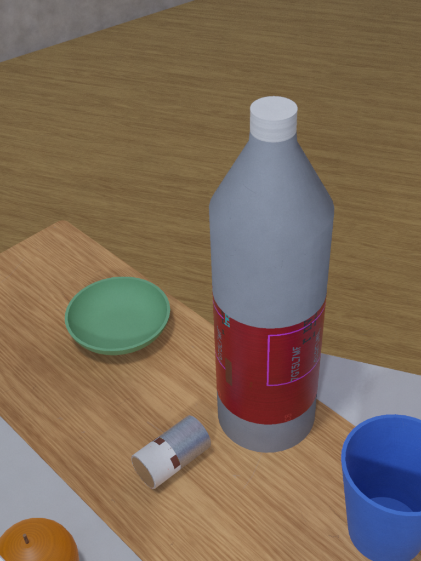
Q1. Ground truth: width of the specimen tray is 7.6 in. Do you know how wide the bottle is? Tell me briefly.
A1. Something like 3.3 in.

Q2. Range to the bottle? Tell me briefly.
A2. That's 21 in.

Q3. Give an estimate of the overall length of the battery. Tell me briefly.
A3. Around 2.6 in long.

